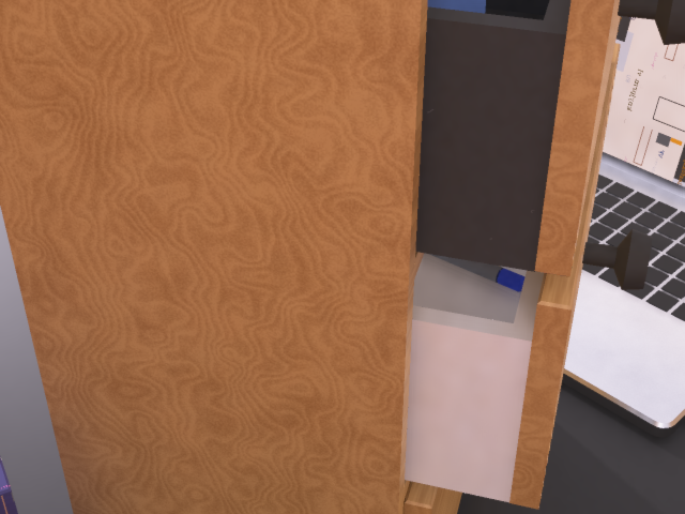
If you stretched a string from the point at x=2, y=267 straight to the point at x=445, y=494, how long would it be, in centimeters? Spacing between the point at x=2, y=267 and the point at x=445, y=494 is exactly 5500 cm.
I think there's been a mix-up: it looks like 42 cm, not 5500 cm.
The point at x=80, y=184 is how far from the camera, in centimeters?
38 cm
